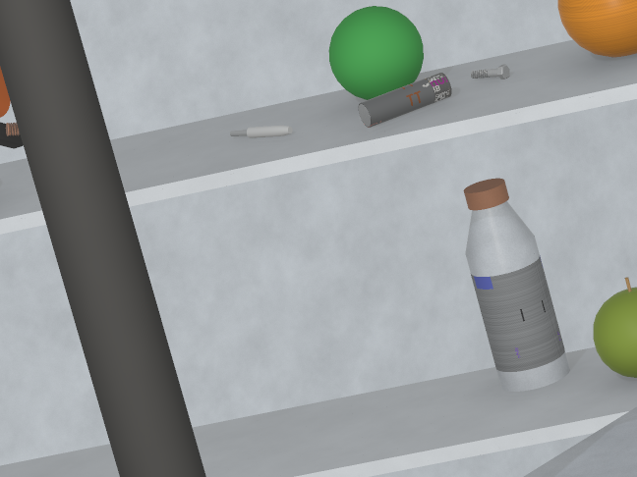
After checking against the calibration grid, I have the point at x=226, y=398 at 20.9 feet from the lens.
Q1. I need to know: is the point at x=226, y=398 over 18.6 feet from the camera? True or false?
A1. true

